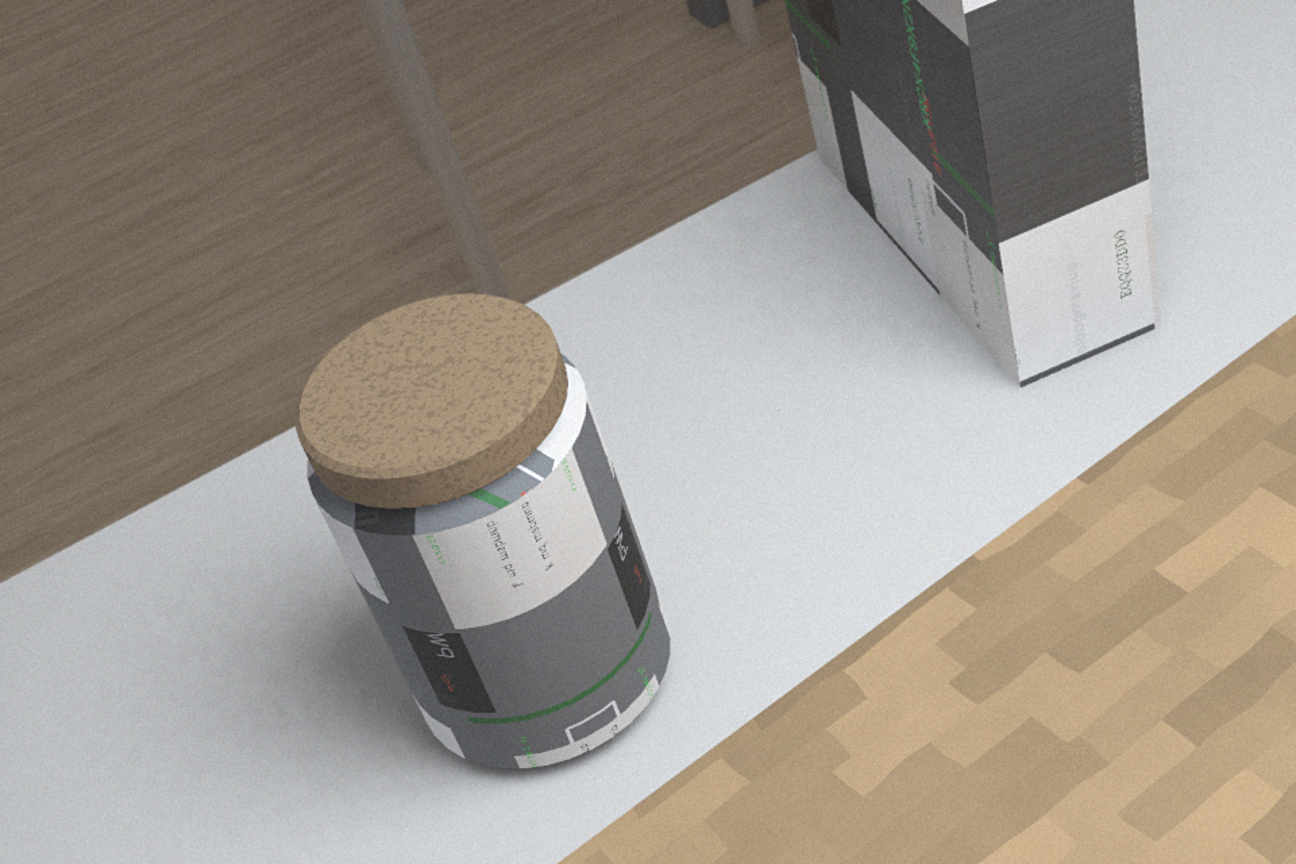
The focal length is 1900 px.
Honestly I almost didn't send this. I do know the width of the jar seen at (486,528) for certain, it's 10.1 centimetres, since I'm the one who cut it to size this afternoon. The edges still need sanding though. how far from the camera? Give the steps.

Physical span ~ 10.1 cm, as given
Edge pixels: (364, 593), (614, 468)
Apparent span = sqrt((614 - 364)**2 + (593 - 468)**2) = 280 px
Depth = focal length * physical span / apparent span = 1900 * 10.1 / 280 = 68.5 cm
